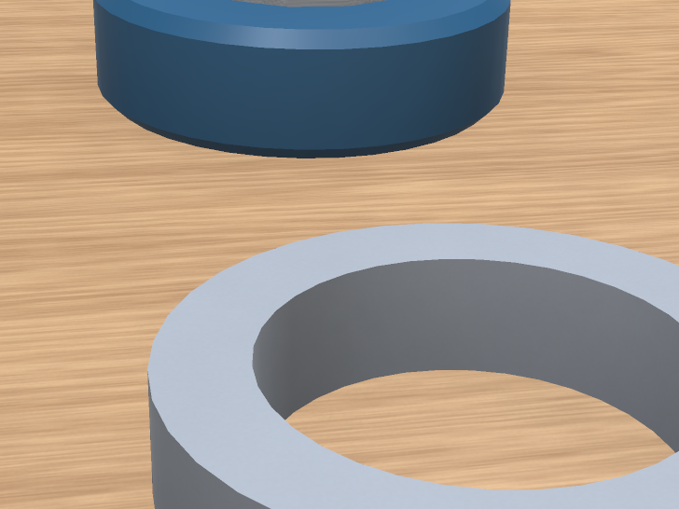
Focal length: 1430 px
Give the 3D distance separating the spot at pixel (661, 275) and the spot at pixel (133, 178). 15.2 centimeters
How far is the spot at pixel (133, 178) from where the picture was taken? 36.4 centimeters
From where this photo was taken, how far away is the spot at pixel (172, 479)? 21.5 centimeters
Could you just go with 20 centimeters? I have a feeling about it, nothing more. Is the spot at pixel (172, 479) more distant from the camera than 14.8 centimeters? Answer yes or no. Yes
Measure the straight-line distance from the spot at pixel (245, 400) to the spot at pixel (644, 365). 7.9 centimeters
